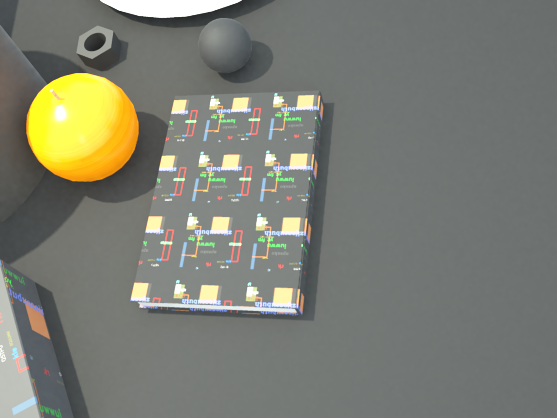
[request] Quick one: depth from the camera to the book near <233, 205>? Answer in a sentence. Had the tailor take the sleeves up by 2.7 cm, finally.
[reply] The camera is separated from the book near <233, 205> by 47.4 cm.
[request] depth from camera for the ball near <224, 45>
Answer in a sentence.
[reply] Relative to the camera, the ball near <224, 45> sits at a depth of 51.5 cm.
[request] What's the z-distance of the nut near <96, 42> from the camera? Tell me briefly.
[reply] The depth of the nut near <96, 42> is 59.1 cm.
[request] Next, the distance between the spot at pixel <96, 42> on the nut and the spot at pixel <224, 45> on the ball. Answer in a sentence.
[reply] In the real scene, the spot at pixel <96, 42> on the nut and the spot at pixel <224, 45> on the ball are separated by 14.3 cm, point to point.
